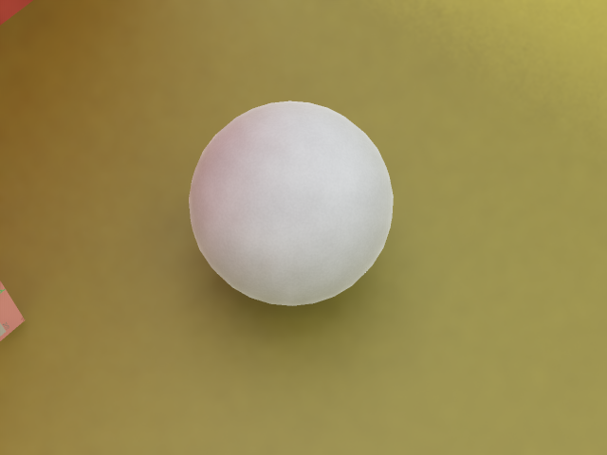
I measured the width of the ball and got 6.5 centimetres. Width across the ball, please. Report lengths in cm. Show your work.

True size ≈ 6.5 cm, as given
There's nothing to calculate: the width is 6.5 cm.
